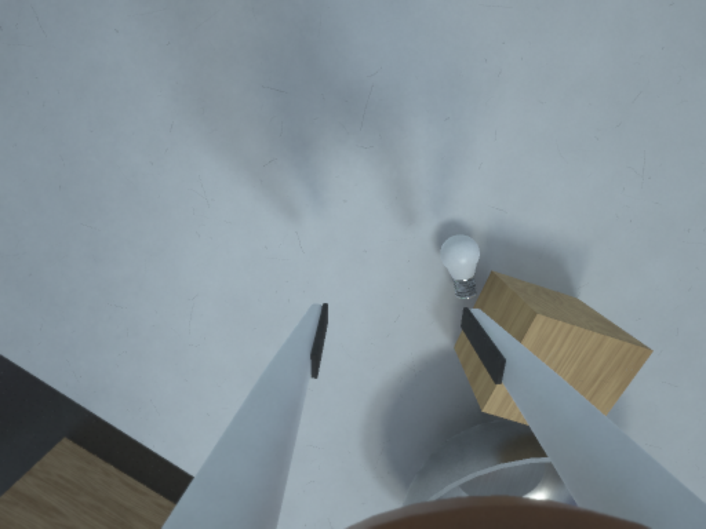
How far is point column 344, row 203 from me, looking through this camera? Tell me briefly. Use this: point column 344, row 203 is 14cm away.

The range from the camera to point column 344, row 203 is 14cm.

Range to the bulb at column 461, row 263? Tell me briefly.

The bulb at column 461, row 263 has a depth from the camera of 13cm.

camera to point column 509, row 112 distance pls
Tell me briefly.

Along the camera's viewing axis, point column 509, row 112 is 13cm out.

